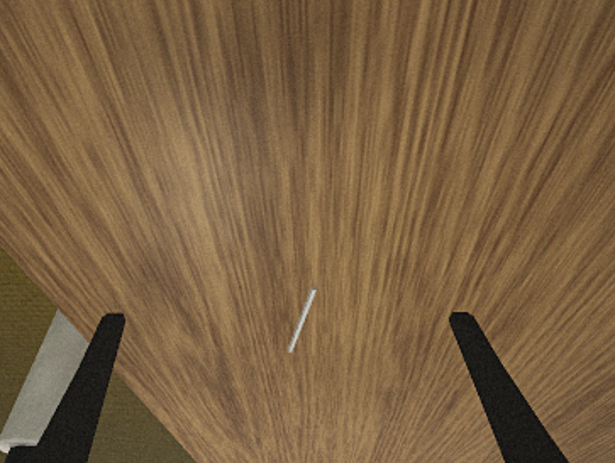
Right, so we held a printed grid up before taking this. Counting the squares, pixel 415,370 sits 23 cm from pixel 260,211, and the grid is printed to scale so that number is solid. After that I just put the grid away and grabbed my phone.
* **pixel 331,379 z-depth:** 36.7 cm
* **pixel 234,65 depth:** 15 cm
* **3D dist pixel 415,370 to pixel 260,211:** 23 cm
